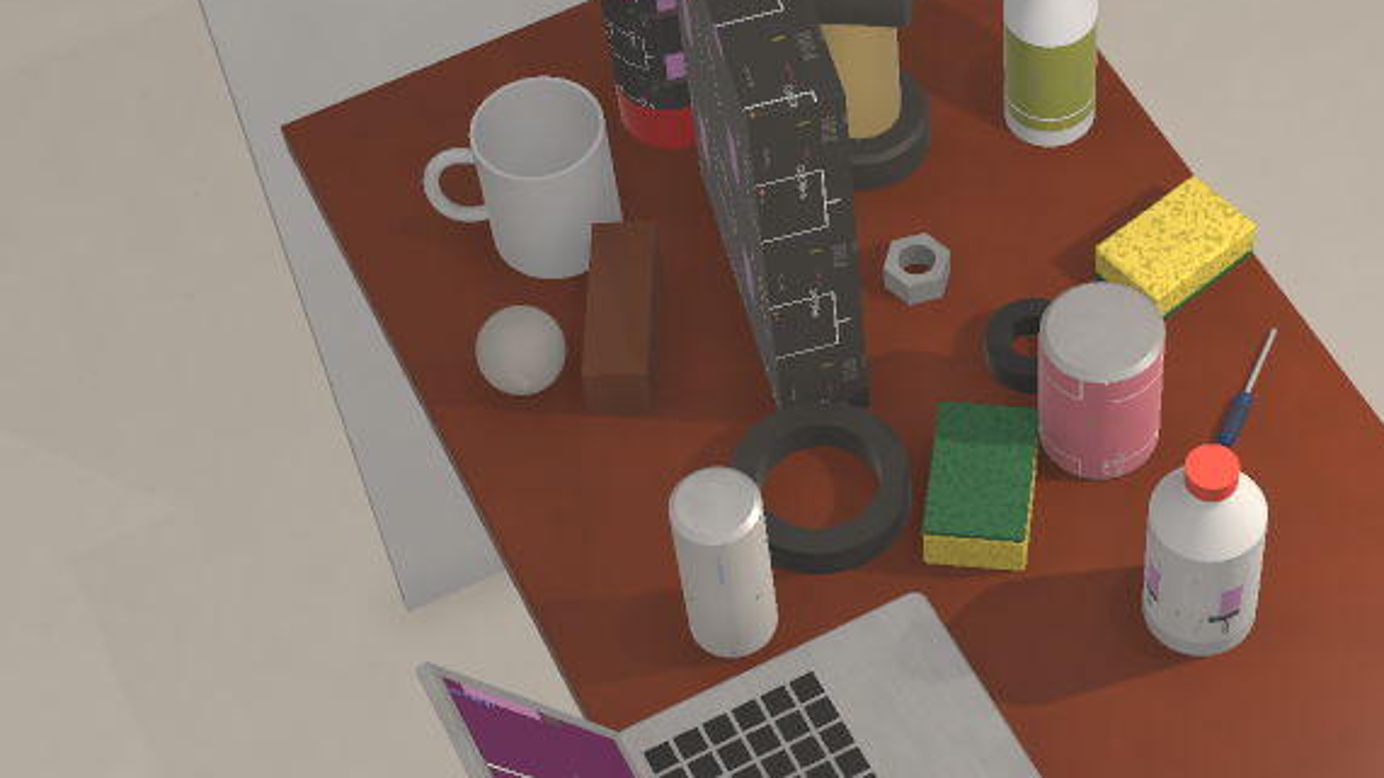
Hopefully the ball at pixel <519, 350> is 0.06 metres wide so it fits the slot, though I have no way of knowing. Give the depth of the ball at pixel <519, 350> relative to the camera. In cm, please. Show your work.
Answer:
Real size: about 5.4 cm
Edges: (490, 319), (551, 381)
Apparent size = sqrt((551 - 490)^2 + (381 - 319)^2) = 87 px
Focal length: about 2920 px
Distance from the camera = focal length * real size / apparent size = 2920 * 5.4 / 87 = 181.2 cm
